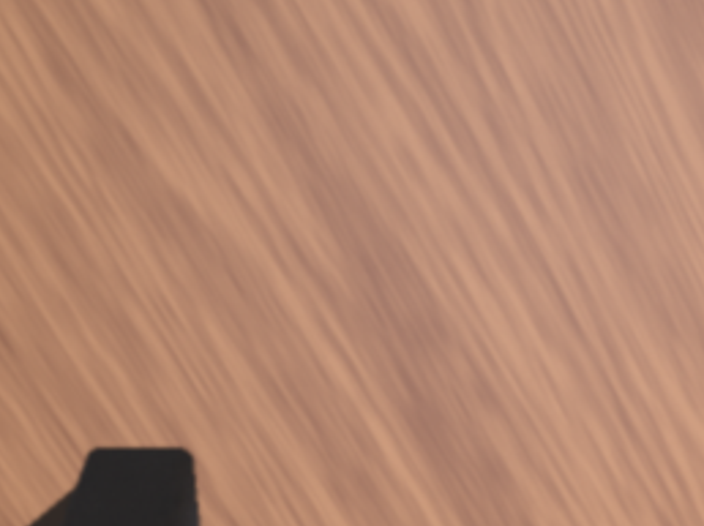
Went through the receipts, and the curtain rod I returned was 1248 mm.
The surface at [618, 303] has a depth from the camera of 371 mm.
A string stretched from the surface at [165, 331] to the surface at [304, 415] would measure 40 mm.
